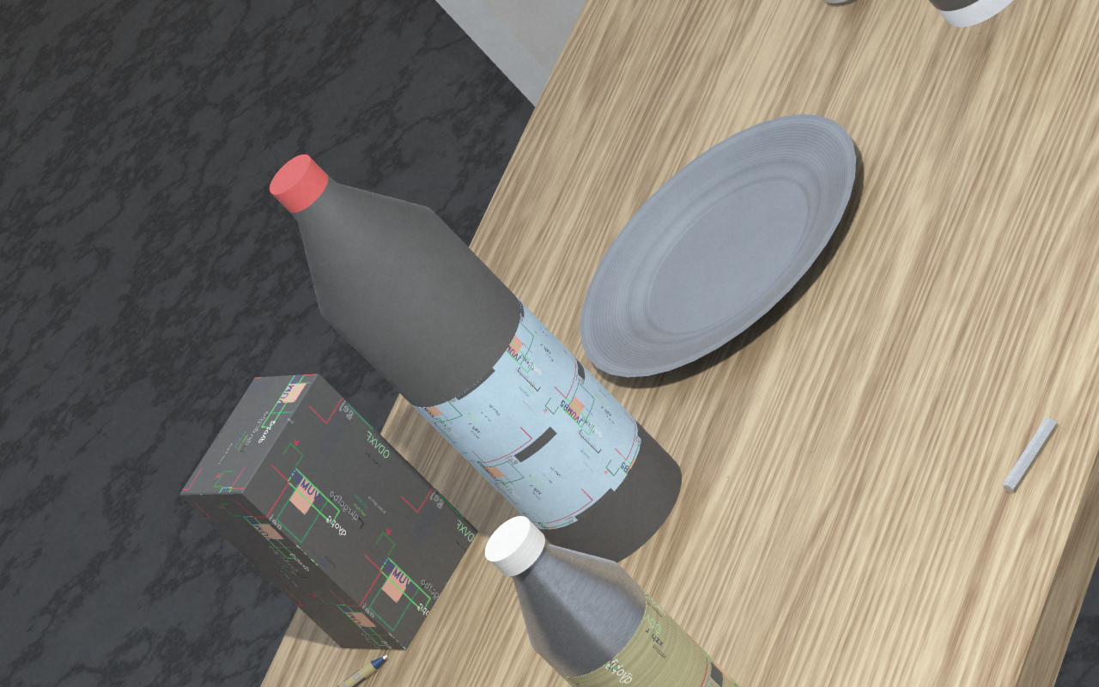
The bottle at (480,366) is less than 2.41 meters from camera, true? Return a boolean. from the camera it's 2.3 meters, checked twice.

True

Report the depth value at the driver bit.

~2.18 meters

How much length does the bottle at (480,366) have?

~0.29 meters

